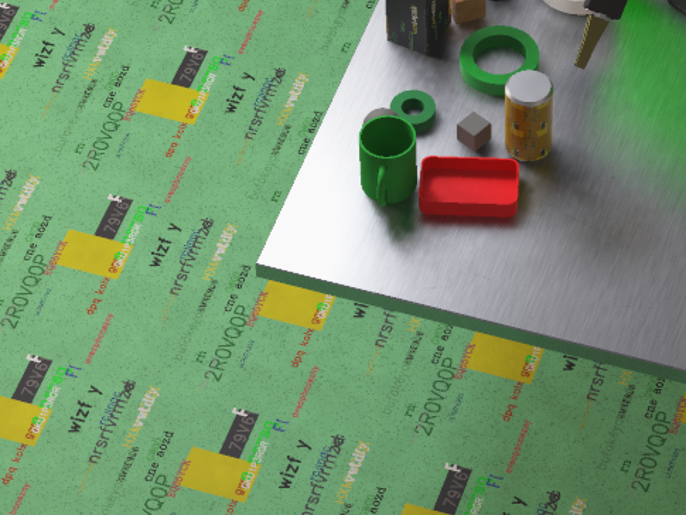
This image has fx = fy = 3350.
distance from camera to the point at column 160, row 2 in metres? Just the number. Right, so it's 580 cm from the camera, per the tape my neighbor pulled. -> 5.8
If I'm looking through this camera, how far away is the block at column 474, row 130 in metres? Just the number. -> 4.65
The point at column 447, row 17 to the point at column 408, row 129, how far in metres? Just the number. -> 0.28
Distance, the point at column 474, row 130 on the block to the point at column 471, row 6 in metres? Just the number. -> 0.24
